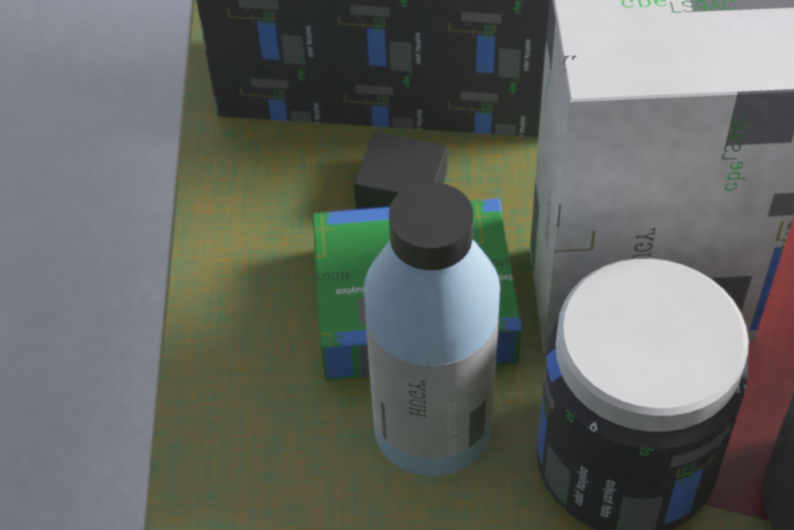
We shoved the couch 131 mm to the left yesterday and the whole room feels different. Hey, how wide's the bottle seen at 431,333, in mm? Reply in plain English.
It measures about 50 mm.
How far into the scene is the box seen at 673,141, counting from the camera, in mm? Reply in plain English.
Close to 521 mm.
